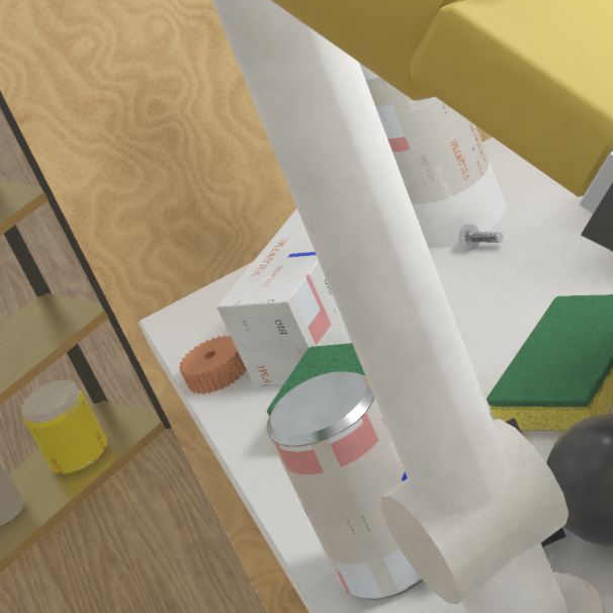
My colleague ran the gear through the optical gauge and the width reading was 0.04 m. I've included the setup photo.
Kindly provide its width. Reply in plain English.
No need to estimate: it's 0.04 m.
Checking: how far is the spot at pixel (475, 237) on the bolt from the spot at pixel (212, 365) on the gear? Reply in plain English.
0.2 m
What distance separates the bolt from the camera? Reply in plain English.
It's 1.32 m away.
